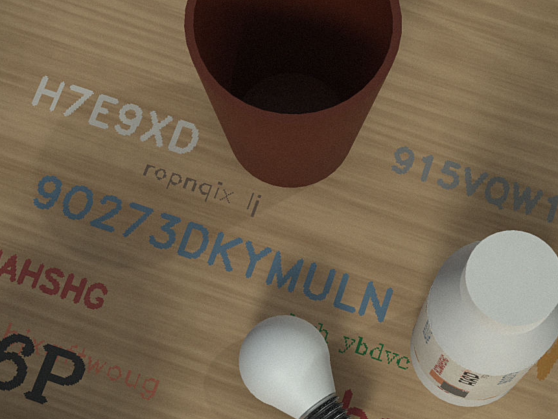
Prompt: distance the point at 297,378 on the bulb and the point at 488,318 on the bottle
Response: Around 9 cm.

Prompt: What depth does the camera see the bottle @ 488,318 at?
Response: Looks like 40 cm.

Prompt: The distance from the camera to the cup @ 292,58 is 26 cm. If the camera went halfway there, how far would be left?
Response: Going by the figure you gave, it's 13 cm.

